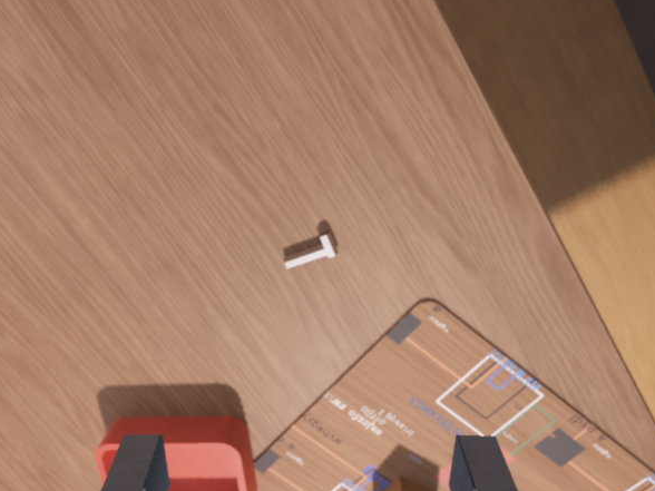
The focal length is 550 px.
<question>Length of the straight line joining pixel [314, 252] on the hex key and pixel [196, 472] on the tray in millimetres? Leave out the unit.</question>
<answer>225</answer>
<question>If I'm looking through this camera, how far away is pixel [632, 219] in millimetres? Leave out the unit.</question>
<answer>1124</answer>
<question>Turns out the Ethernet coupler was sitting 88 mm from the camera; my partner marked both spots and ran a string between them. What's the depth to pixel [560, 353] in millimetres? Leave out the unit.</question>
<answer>399</answer>
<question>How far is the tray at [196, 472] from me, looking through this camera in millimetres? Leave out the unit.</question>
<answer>454</answer>
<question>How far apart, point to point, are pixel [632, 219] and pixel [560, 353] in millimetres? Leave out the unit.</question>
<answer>857</answer>
